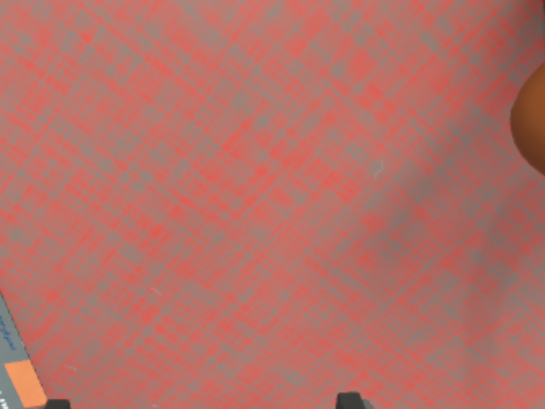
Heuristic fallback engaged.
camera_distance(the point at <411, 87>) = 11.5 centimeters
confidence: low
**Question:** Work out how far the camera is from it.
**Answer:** 14.4 centimeters

